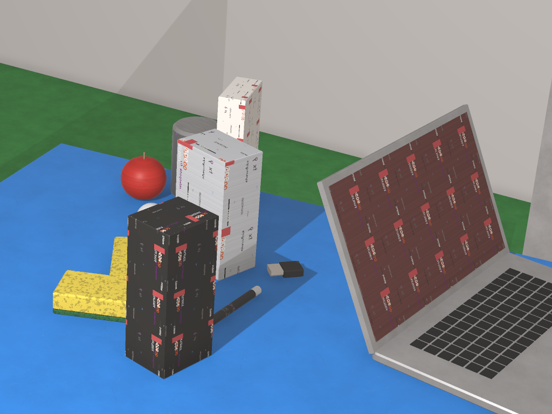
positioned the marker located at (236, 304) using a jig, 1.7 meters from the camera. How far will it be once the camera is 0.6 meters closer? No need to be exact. 1.1 meters
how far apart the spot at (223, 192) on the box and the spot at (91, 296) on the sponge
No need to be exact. 0.2 meters
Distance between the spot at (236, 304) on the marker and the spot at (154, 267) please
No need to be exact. 0.2 meters
